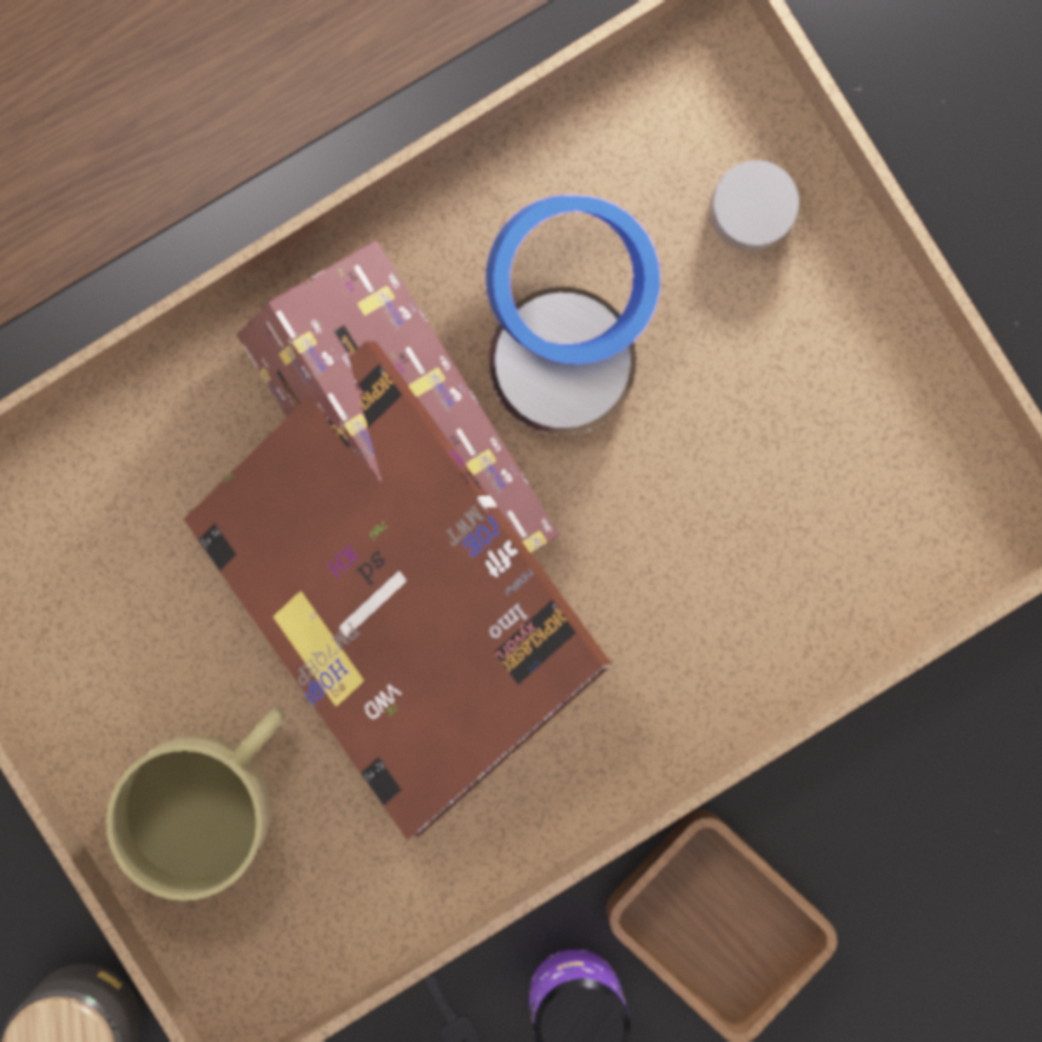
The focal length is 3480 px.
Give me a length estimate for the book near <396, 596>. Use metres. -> About 0.23 m
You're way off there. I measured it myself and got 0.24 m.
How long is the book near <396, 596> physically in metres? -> 0.24 m
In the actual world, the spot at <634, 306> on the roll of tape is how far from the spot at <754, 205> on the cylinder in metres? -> About 0.1 m
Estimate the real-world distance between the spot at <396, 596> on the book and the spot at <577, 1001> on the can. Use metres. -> About 0.25 m
